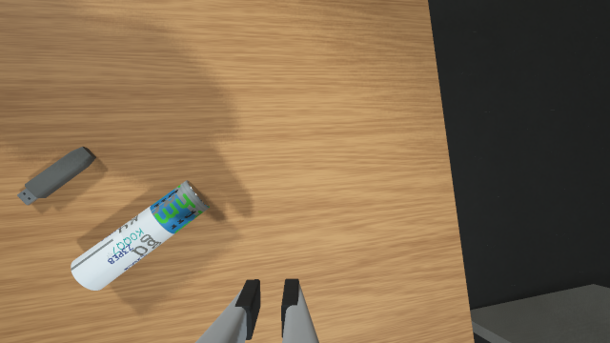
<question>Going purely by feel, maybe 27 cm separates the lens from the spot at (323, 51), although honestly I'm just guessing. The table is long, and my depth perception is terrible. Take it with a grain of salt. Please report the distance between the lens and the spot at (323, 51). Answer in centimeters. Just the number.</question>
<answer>19.6</answer>
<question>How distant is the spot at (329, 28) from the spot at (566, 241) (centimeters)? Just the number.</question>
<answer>160.9</answer>
